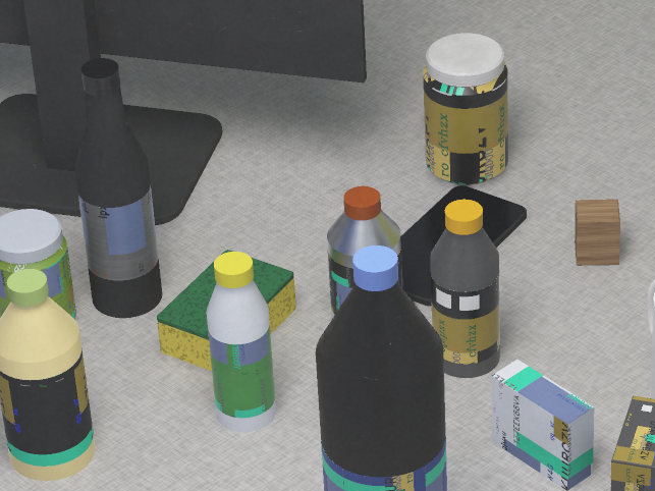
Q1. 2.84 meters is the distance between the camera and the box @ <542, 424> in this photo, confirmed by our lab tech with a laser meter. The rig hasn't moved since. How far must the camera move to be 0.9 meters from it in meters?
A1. 1.94

